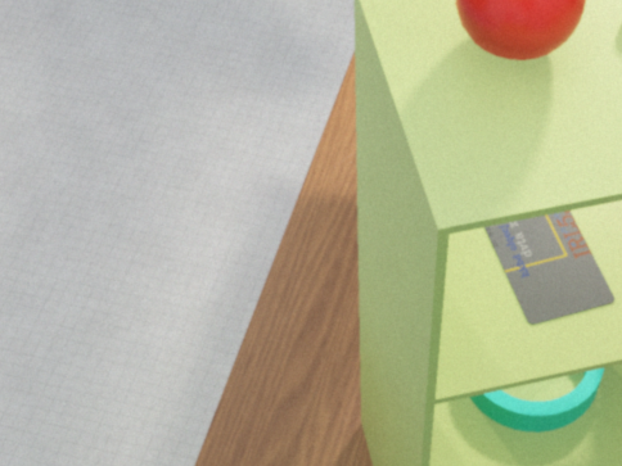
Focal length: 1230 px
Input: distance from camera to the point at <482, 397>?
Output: ~81.9 cm.
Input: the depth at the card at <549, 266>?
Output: ~71.5 cm.
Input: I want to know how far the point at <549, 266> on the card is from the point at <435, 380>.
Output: ~11.6 cm.
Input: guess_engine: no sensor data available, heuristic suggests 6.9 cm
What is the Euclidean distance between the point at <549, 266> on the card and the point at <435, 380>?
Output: ~11.6 cm.
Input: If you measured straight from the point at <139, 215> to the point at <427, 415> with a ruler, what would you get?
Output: ~135.3 cm.
